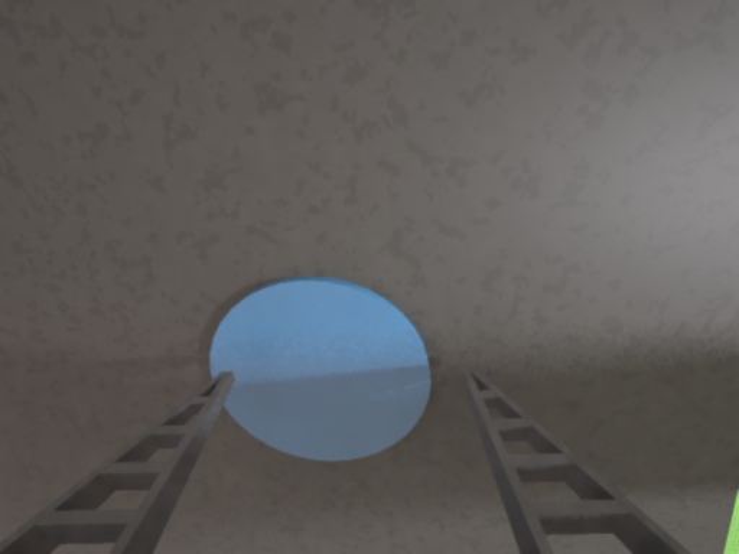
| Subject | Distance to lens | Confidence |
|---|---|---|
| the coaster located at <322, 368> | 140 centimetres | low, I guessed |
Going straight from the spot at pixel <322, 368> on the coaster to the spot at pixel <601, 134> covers 12 centimetres.
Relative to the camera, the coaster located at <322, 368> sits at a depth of 11 centimetres.
